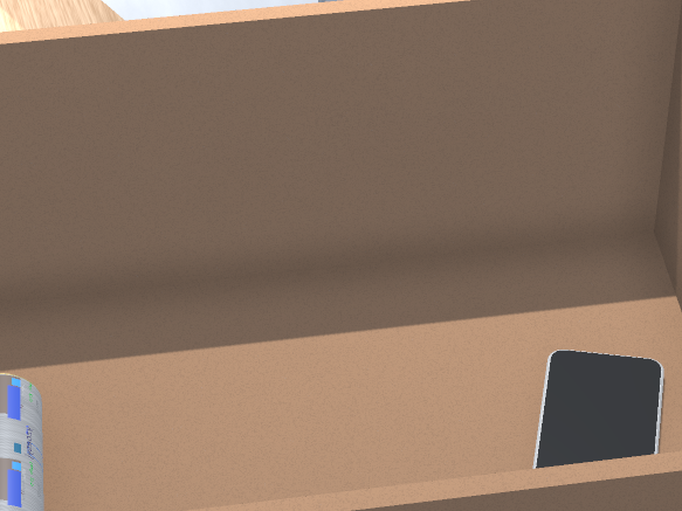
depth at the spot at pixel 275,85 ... 120.5 centimetres
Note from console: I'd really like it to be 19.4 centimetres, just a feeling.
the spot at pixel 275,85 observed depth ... 120.5 centimetres
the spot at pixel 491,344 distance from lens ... 126.2 centimetres
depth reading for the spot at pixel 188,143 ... 122.9 centimetres
